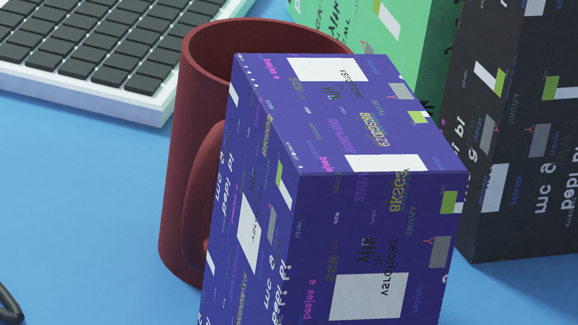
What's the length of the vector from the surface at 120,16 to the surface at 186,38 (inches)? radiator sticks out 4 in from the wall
around 9.2 in
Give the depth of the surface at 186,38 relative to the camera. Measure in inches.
around 31.8 in
